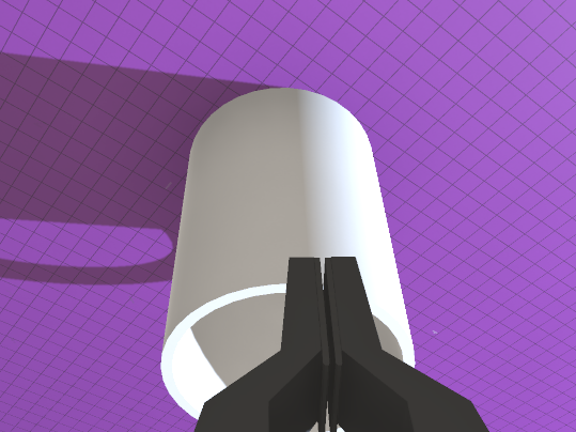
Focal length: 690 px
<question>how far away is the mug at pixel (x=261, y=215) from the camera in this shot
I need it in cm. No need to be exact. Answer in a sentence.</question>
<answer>Seen from the camera, the mug at pixel (x=261, y=215) lies at a depth of 18 centimetres.</answer>
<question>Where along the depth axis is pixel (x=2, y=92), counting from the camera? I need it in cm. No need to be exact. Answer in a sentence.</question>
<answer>Seen from the camera, pixel (x=2, y=92) lies at a depth of 23 centimetres.</answer>
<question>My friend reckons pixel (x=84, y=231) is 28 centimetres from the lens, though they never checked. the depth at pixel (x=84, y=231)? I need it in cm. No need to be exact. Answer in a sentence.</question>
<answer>Pixel (x=84, y=231) is at a depth of 27 centimetres.</answer>
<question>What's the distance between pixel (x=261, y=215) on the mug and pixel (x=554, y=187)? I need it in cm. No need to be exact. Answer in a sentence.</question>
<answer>The Euclidean distance from pixel (x=261, y=215) on the mug to pixel (x=554, y=187) measures 14 centimetres.</answer>
